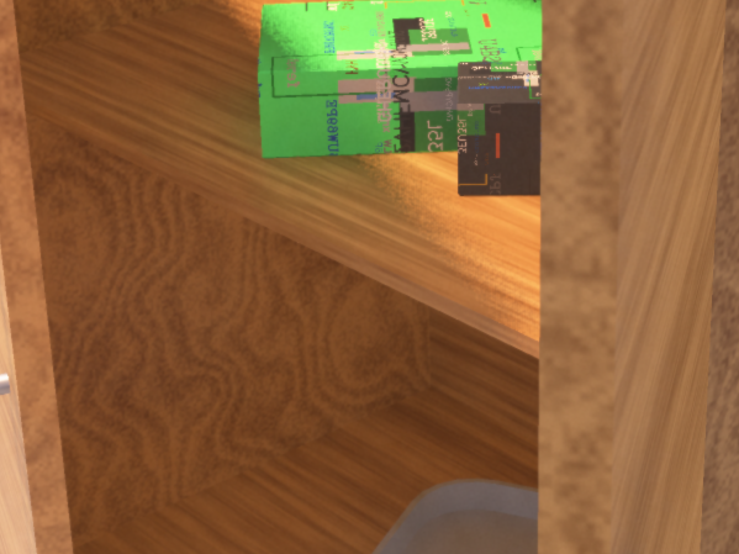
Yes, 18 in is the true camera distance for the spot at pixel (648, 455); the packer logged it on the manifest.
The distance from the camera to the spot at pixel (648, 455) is 18 in.
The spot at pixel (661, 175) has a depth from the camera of 17 in.
